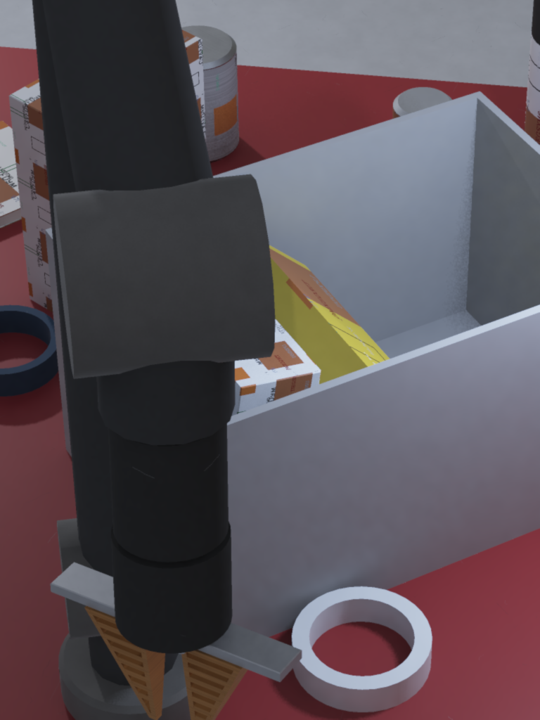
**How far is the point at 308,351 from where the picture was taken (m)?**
1.69

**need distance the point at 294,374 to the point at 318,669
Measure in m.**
0.21

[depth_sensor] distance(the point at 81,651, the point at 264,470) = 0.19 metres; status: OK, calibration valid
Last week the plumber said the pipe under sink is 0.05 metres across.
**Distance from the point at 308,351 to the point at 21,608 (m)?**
0.29

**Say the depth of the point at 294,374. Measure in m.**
1.59

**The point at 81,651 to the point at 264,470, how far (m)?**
0.19

